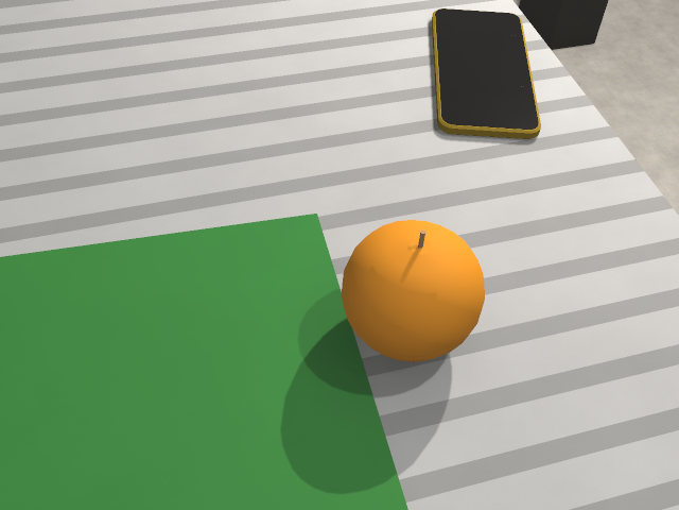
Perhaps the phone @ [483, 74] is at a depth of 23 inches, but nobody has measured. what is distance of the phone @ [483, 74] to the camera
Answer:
Around 24.4 inches
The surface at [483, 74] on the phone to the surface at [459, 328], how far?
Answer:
Around 10.4 inches
